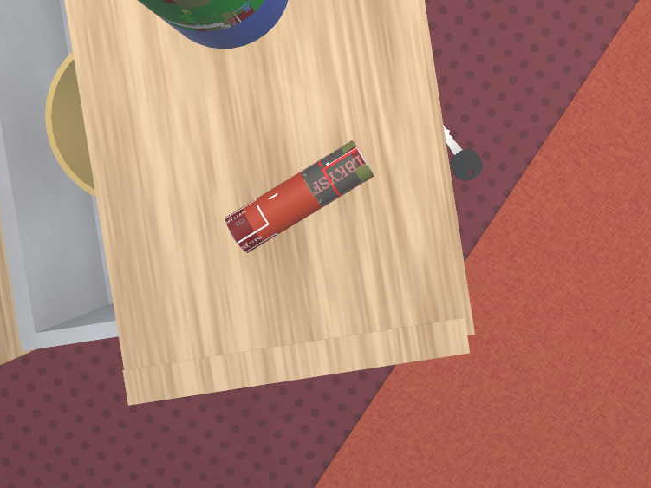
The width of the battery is 1.8 cm.
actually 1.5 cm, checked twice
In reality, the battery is 1.5 cm wide.
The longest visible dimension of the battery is 5.5 cm.
